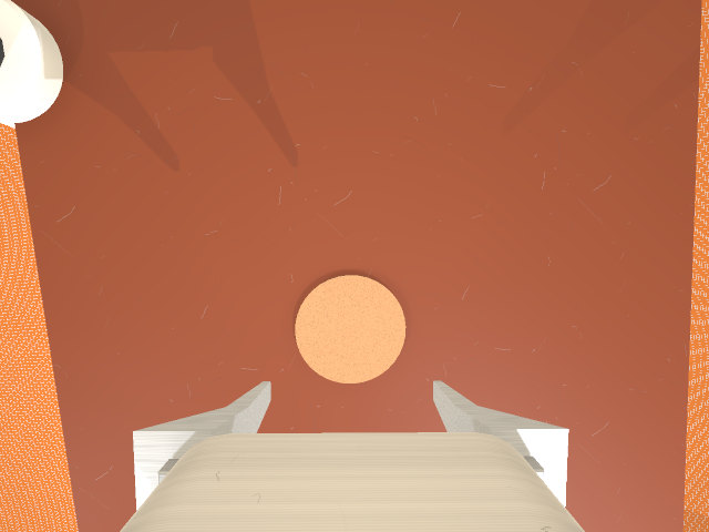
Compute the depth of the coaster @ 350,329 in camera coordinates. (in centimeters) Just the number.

25.4

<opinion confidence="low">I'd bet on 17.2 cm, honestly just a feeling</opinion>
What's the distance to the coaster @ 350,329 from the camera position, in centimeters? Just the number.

25.4

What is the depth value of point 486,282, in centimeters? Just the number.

25.9

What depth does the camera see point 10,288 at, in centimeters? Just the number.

115

